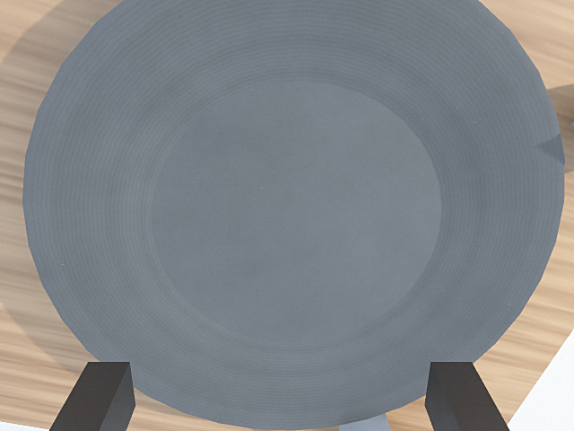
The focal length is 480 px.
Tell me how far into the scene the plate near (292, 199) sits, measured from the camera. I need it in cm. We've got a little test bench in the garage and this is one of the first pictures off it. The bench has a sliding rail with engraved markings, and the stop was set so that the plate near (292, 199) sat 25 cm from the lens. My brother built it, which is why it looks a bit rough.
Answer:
25 cm
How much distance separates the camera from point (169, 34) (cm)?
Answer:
20.2 cm
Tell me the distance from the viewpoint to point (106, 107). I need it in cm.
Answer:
21.5 cm
